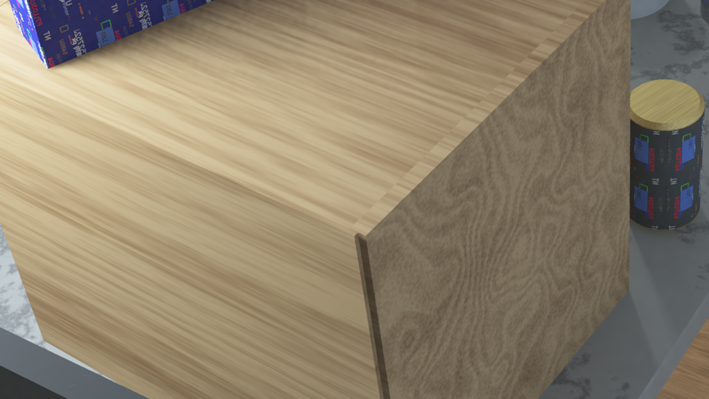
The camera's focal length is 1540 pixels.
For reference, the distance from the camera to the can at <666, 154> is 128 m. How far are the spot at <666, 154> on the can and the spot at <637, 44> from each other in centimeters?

29 cm

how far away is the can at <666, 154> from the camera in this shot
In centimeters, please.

I think there's been a mix-up: it looks like 128 cm, not 128 m.

